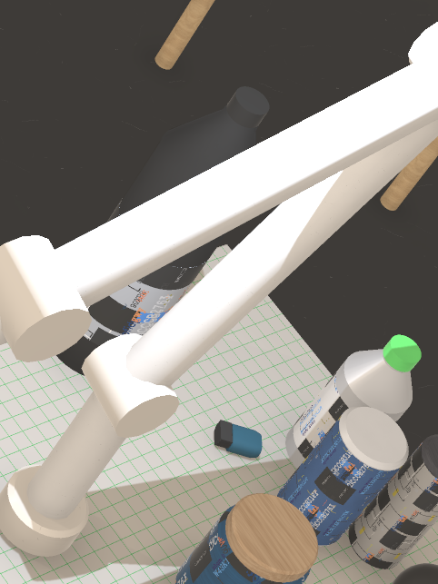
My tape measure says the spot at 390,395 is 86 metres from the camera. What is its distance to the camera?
Roughly 2.04 metres. The 86 metres figure must have the wrong number or unit.
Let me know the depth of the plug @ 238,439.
2.07 metres.
